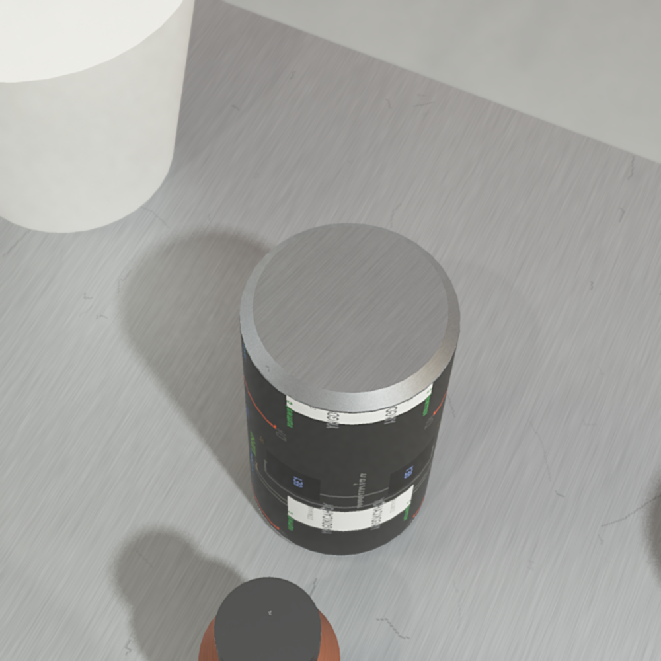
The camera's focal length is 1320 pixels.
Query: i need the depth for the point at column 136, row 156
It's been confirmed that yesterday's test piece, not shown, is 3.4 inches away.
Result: 20.3 inches
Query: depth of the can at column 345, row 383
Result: 14.8 inches
